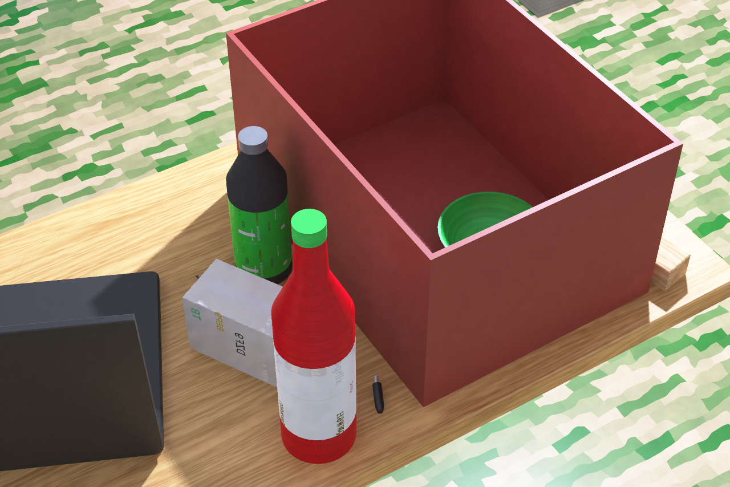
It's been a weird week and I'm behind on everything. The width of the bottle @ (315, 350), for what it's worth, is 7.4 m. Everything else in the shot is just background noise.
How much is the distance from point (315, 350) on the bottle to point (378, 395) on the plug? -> Approximately 19.2 cm
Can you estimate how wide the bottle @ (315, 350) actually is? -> Roughly 7.4 cm. The 7.4 m figure must have the wrong number or unit.
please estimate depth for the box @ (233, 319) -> Approximately 129.7 cm
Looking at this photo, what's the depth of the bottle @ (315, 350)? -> Approximately 114.8 cm
